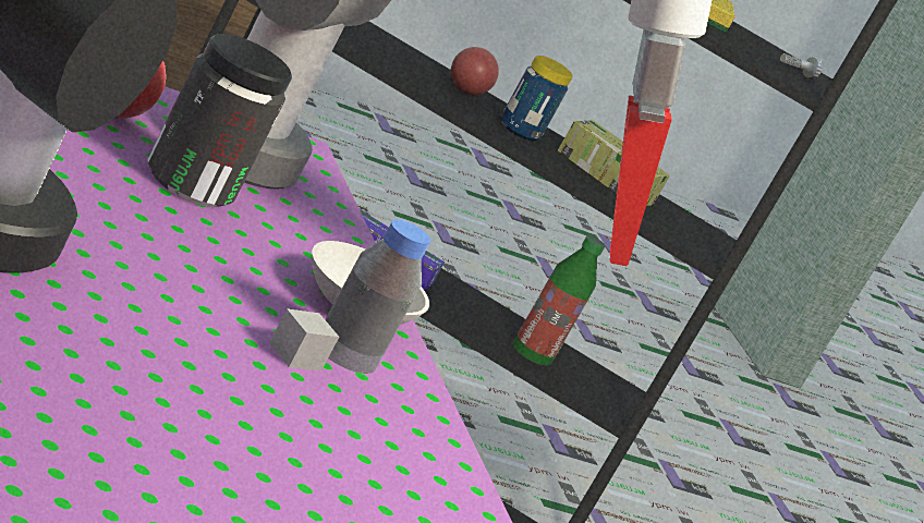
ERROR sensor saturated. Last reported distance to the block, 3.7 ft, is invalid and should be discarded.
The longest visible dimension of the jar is 0.4 ft.
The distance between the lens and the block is 5.1 ft.
